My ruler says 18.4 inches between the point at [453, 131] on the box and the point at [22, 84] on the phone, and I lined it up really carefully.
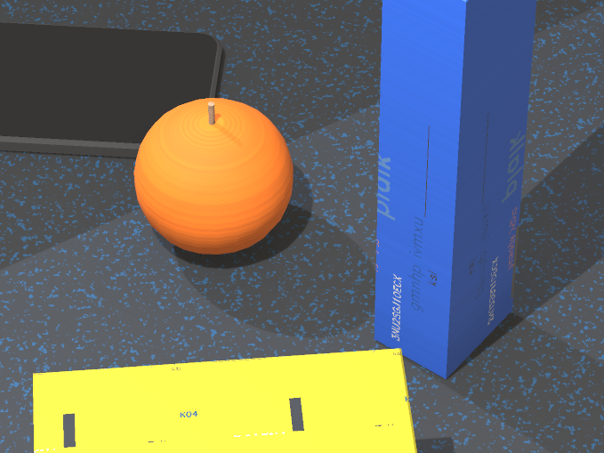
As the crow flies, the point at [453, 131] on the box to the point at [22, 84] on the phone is 18.4 inches.
